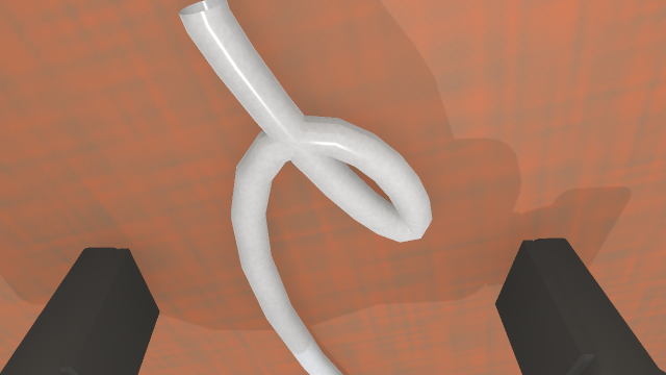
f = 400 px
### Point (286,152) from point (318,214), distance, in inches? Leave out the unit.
0.9

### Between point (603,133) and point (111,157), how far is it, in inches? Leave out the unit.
3.6

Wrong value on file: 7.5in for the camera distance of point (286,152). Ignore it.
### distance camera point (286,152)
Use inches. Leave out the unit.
2.6

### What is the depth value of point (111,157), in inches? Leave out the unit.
2.9

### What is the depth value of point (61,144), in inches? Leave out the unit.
2.8

